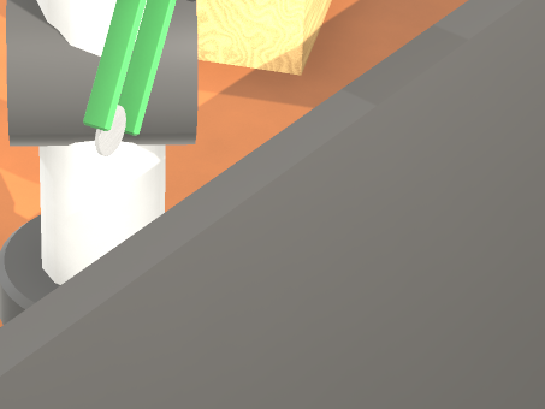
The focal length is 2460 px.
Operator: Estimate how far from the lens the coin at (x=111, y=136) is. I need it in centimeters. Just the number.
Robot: 91
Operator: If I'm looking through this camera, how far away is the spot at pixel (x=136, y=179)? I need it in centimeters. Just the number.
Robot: 127
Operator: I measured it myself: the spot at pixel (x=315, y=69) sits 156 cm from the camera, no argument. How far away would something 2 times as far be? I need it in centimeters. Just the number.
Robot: 312
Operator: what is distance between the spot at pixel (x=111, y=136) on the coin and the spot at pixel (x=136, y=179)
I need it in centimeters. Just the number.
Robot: 35
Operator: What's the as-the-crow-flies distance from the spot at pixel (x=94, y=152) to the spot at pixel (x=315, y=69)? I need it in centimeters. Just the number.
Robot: 34
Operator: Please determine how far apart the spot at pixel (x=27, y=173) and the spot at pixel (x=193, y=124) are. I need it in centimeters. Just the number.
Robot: 24
